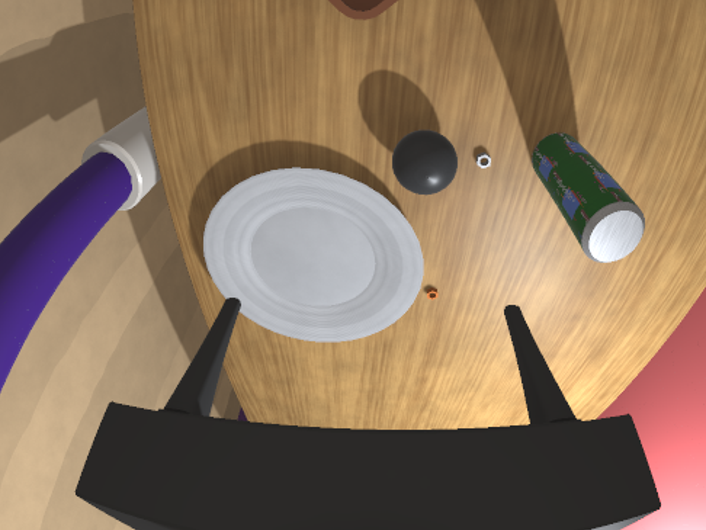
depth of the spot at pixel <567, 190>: 25 centimeters.
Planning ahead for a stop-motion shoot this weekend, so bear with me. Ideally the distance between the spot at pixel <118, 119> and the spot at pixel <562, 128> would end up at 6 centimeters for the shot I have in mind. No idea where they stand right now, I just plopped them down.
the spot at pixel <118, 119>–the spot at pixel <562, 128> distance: 68 centimeters.
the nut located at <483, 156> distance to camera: 33 centimeters.
